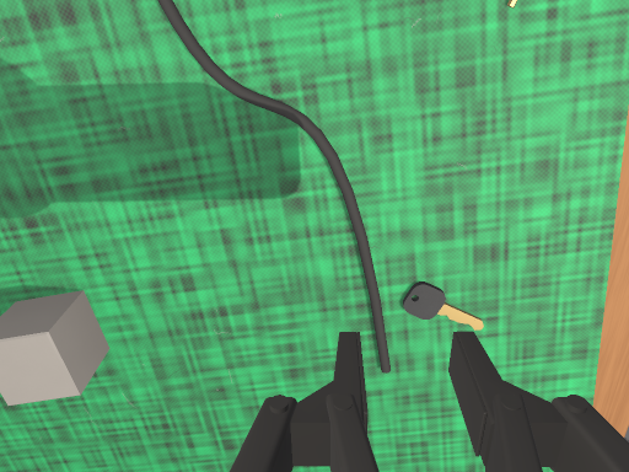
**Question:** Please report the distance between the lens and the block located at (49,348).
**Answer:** The depth of the block located at (49,348) is 23.2 cm.

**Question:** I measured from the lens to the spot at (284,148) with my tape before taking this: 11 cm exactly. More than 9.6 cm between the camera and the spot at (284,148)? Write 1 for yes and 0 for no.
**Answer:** 1

